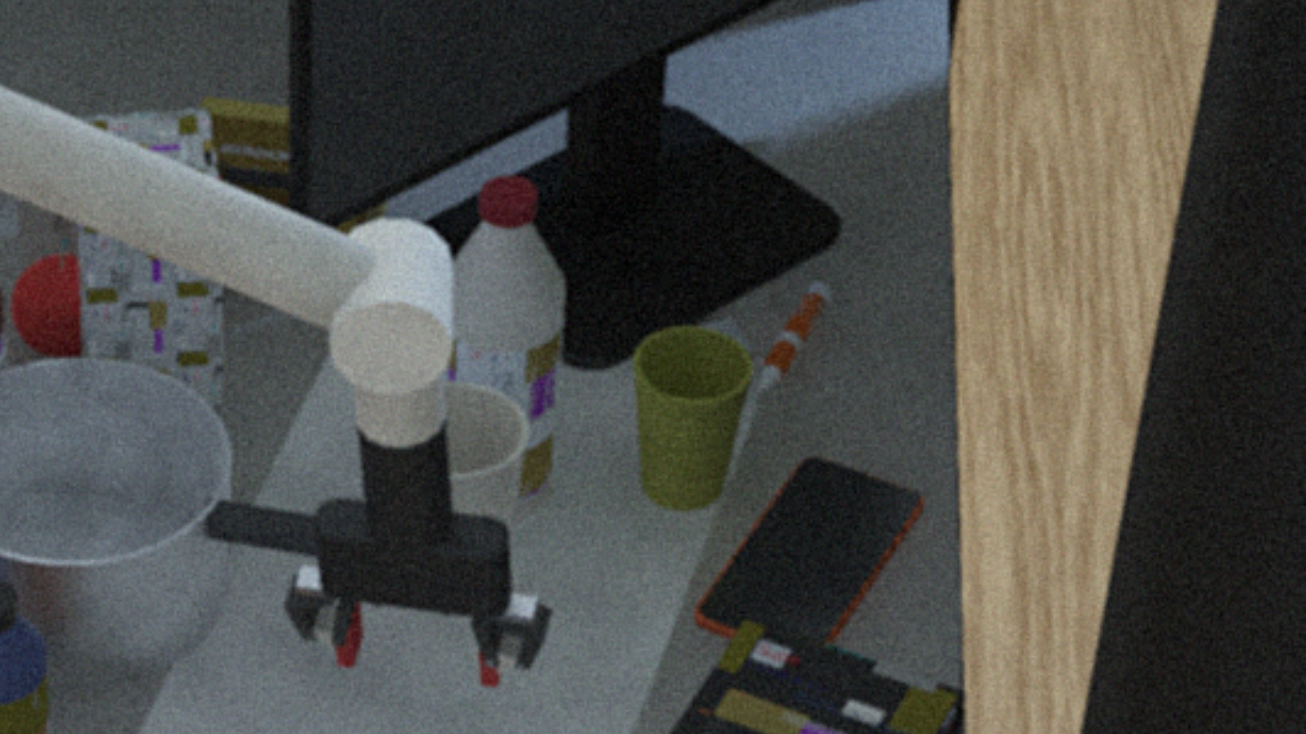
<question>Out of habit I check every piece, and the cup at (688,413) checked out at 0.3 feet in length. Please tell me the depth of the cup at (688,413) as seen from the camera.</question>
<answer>roughly 6.9 feet</answer>
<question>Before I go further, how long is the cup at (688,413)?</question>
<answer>0.3 feet</answer>
